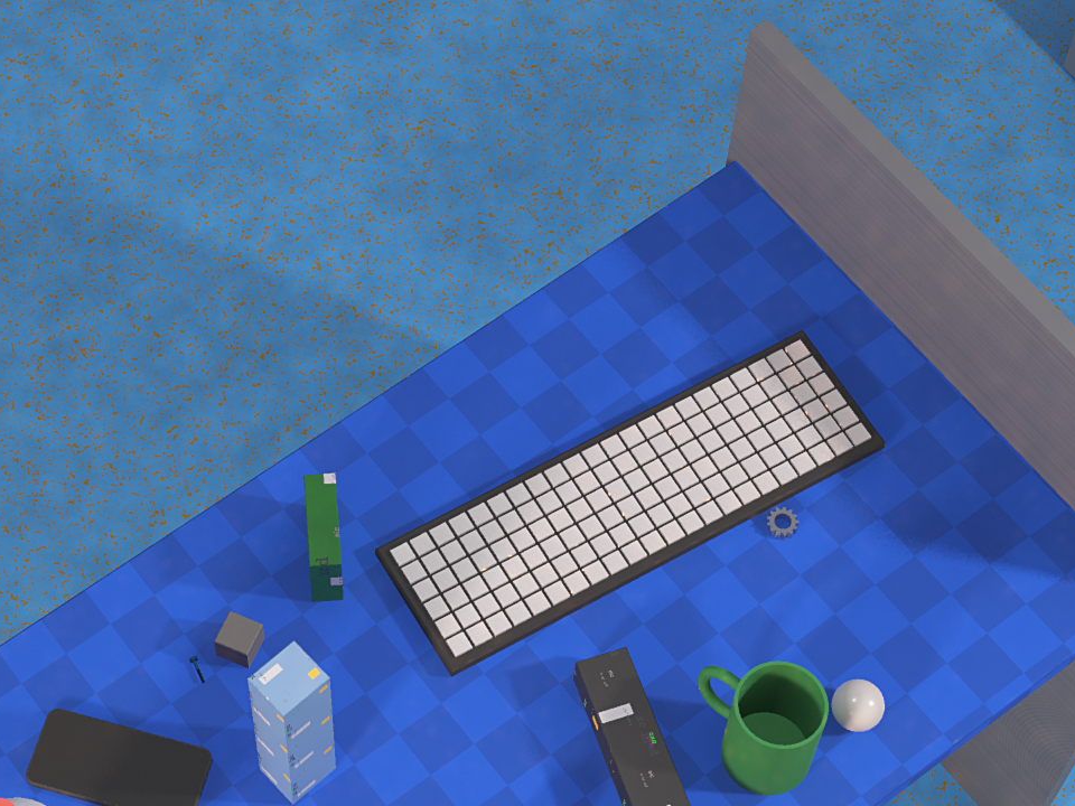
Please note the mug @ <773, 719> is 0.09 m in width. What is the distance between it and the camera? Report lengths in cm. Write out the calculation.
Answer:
Actual size: about 9.0 cm, as given
Edges: (723, 736), (827, 704)
Size in pixels = sqrt((827 - 723)^2 + (736 - 704)^2) = 109 px
Focal length: about 2760 px
Depth = focal length * actual size / size in pixels = 2760 * 9.0 / 109 = 227.9 cm
